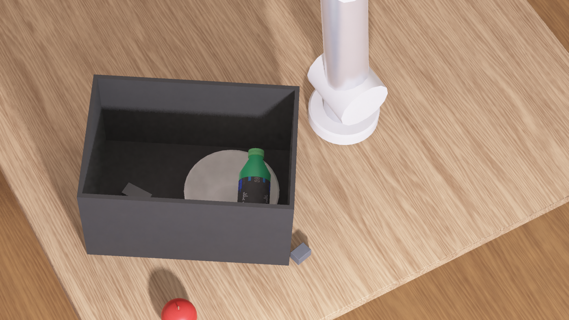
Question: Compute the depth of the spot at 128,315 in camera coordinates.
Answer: Roughly 2.54 m

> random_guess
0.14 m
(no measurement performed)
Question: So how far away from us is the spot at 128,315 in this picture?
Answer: Roughly 2.54 m

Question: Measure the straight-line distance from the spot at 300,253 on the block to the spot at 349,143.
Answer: Roughly 0.27 m

